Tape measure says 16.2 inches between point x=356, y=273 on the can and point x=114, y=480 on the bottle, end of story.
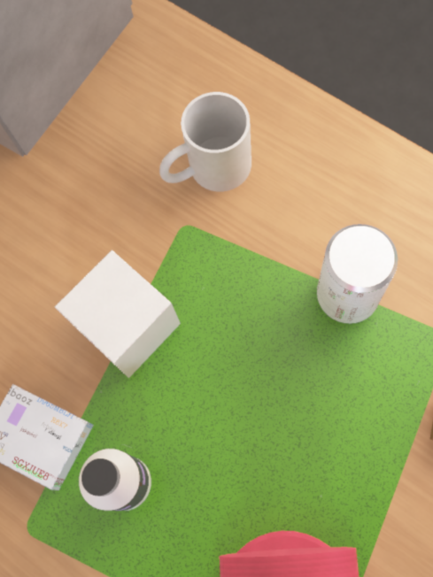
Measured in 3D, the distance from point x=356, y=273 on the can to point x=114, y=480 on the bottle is 16.2 inches.
